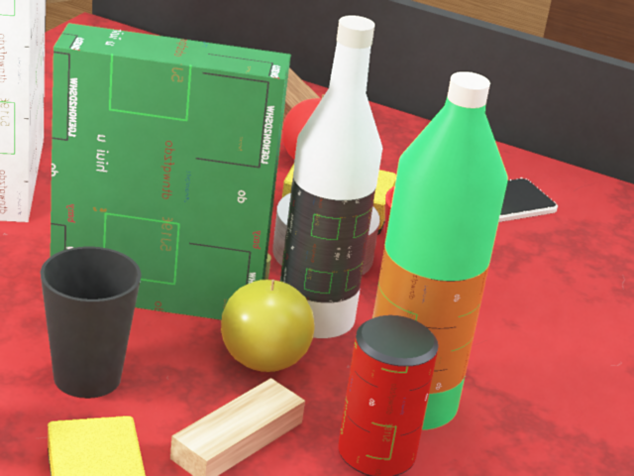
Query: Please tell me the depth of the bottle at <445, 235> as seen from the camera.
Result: Maybe 1.06 m.
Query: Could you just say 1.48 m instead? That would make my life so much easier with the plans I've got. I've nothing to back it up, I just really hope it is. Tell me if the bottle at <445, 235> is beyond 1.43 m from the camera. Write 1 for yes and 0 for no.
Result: 0
